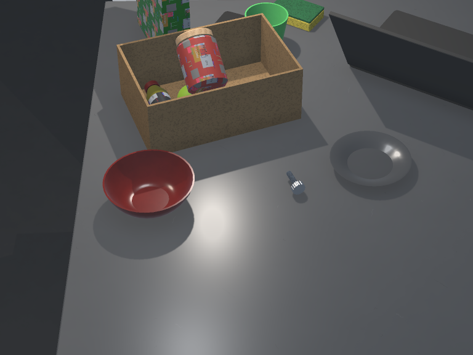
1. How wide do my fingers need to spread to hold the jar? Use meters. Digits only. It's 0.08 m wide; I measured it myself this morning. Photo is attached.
0.08
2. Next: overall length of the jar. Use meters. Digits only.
0.12
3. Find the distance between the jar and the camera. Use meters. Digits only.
1.93
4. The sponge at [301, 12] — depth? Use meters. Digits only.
2.29
